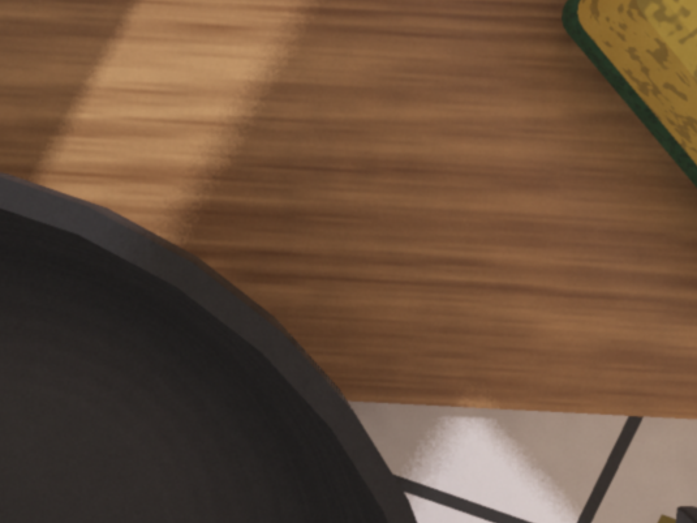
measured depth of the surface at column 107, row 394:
121 millimeters
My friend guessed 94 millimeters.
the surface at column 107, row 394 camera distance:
121 millimeters
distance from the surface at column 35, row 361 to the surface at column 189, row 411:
25 millimeters
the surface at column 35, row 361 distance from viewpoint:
119 millimeters
